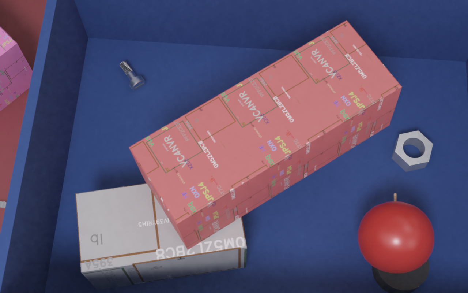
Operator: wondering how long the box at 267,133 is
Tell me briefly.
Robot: 20.2 cm or so.
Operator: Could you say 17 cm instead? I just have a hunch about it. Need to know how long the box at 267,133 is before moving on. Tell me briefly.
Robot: Roughly 20.2 cm.
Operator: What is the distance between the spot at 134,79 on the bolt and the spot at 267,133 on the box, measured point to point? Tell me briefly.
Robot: Around 21.3 cm, point to point.
